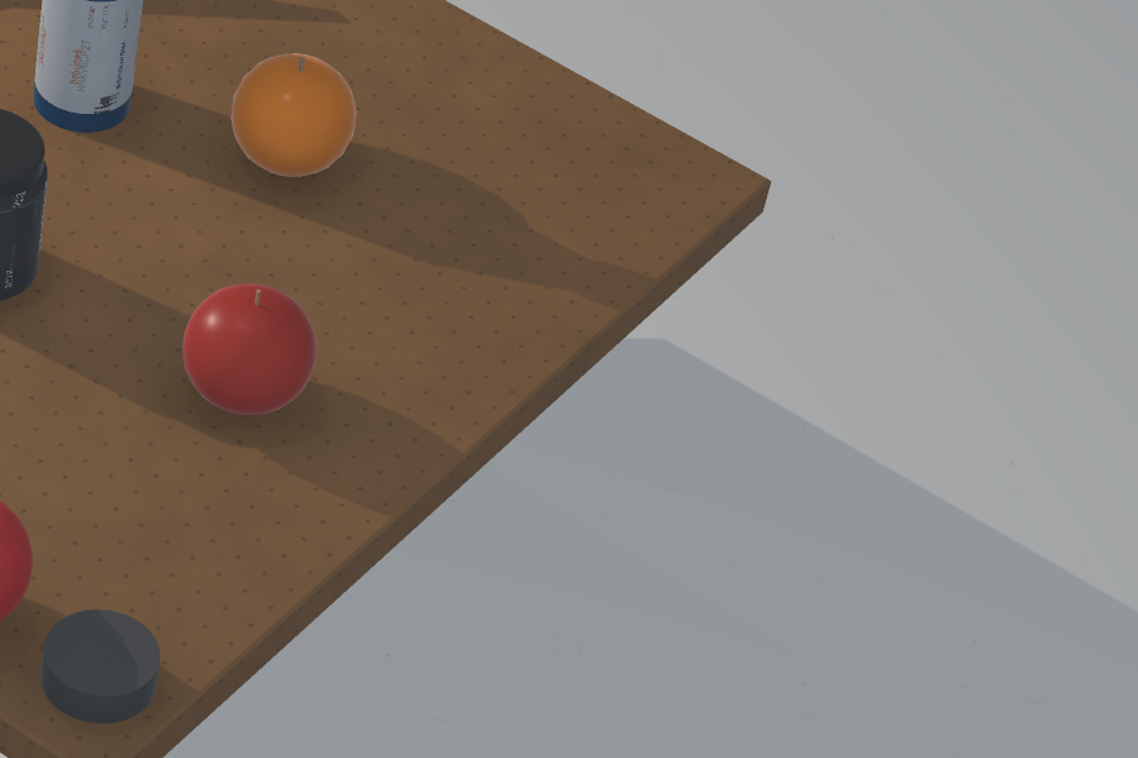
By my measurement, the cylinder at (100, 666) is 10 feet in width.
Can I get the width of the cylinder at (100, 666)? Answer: That 10 feet doesn't fit this picture. I'd estimate 0.2 feet.
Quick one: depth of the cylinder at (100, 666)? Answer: Maybe 6.8 feet.
